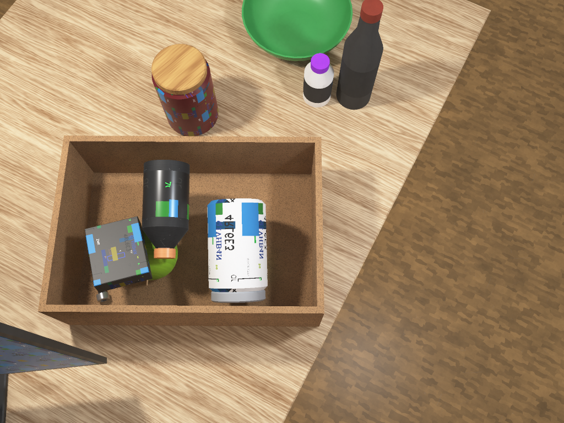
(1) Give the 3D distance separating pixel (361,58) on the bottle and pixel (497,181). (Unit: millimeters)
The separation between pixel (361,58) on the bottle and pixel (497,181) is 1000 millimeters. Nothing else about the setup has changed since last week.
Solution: 1000 millimeters
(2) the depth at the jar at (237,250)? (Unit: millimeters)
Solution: 781 millimeters
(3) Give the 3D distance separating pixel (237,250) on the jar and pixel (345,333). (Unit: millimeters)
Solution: 847 millimeters
